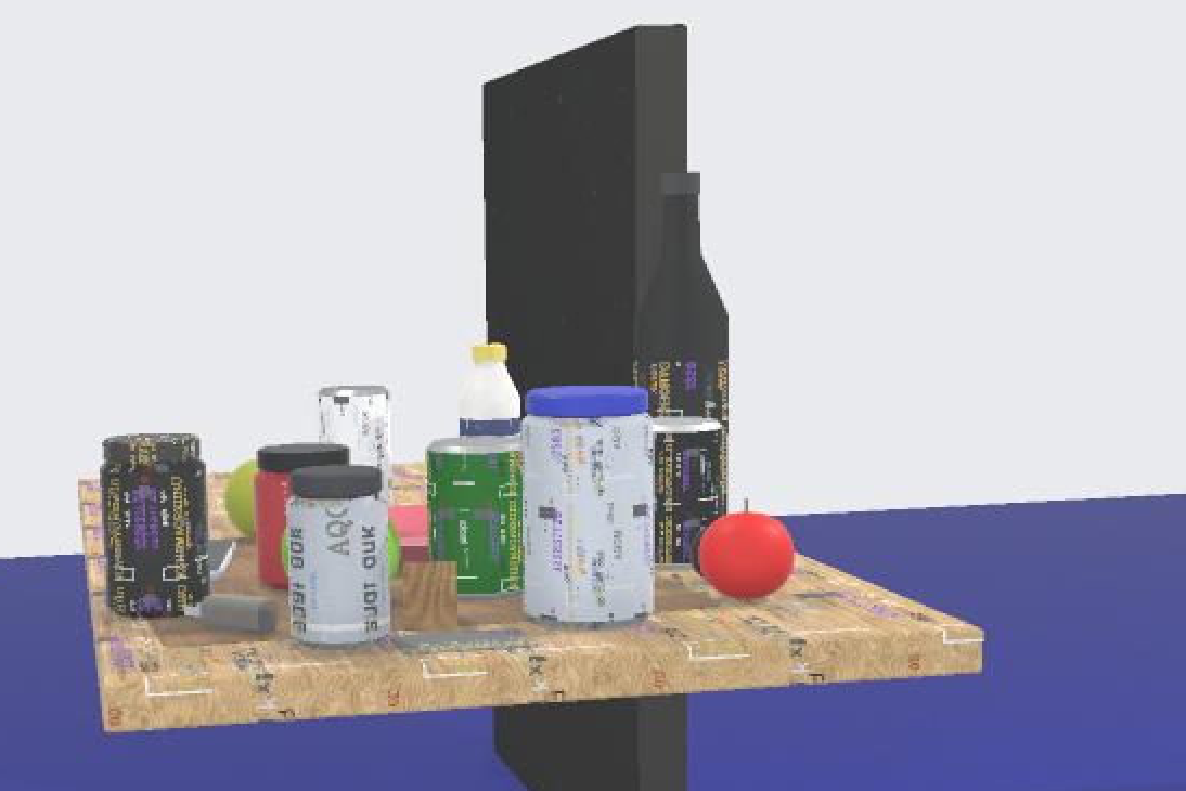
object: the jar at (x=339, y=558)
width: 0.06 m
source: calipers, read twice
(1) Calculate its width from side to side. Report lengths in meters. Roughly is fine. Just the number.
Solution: 0.06
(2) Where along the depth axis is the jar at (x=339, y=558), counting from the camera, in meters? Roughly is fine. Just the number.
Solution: 1.14
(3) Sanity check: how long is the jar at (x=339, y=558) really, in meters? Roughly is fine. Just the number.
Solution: 0.11
